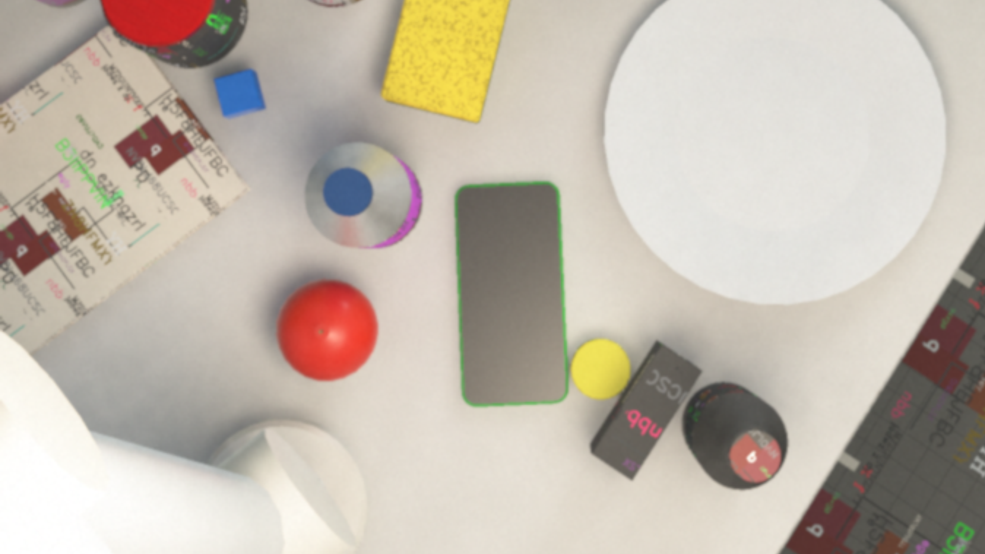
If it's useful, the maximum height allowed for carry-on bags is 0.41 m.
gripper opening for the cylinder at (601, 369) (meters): 0.04
